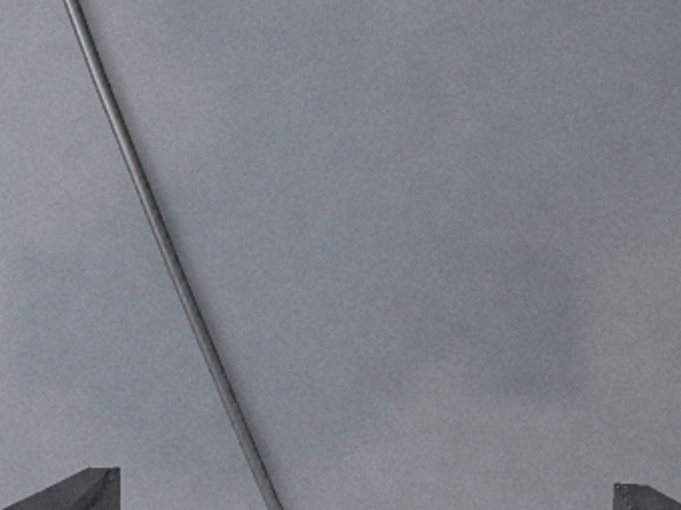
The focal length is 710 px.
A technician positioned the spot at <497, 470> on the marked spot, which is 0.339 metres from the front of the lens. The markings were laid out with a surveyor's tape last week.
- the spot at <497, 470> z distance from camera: 0.339 metres
